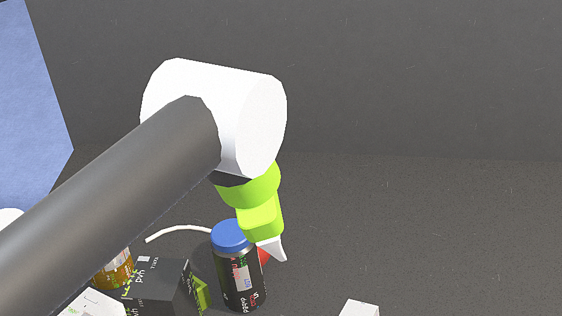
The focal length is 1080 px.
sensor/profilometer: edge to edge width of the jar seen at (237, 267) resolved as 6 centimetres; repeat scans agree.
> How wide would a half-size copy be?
3 centimetres.
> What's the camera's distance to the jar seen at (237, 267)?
148 centimetres.
